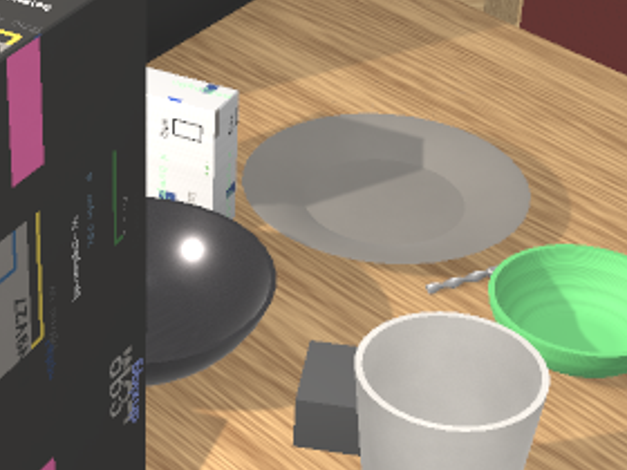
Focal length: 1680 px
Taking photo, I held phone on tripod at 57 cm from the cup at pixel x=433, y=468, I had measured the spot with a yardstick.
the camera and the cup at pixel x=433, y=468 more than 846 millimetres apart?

no

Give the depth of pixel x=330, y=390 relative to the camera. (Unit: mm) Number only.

670

